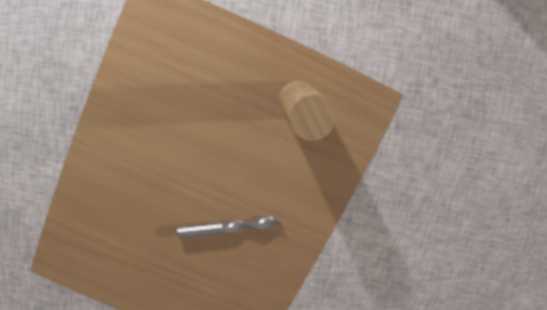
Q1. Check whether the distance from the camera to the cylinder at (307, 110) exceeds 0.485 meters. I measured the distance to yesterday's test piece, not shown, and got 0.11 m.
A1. No

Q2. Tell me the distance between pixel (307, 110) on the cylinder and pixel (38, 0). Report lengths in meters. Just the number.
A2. 0.265

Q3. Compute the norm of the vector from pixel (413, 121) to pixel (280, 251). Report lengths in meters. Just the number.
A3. 0.182

